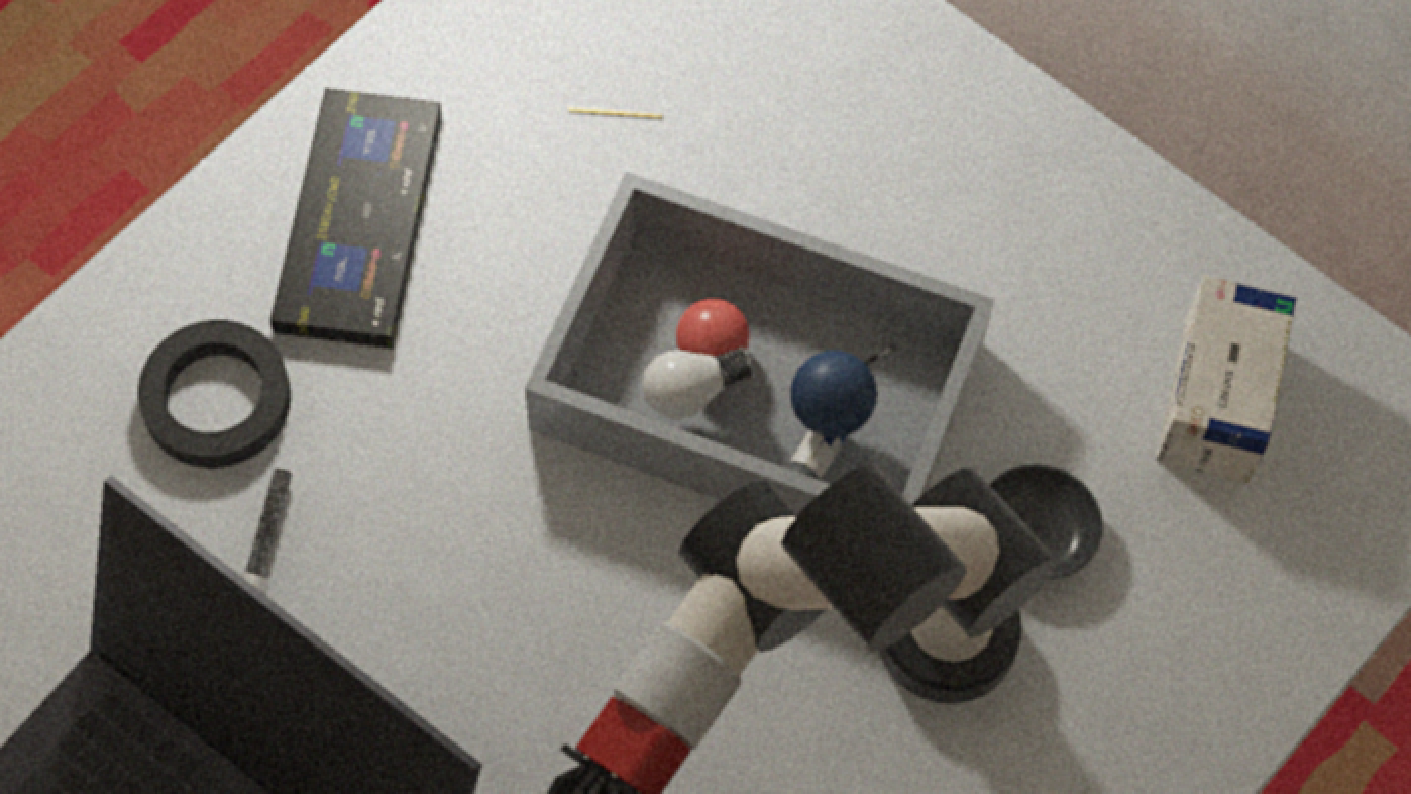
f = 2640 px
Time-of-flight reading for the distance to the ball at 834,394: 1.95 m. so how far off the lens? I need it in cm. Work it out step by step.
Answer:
Distance ≈ 195.0 cm (your figure)
There's nothing to calculate: the depth is 195.0 cm.
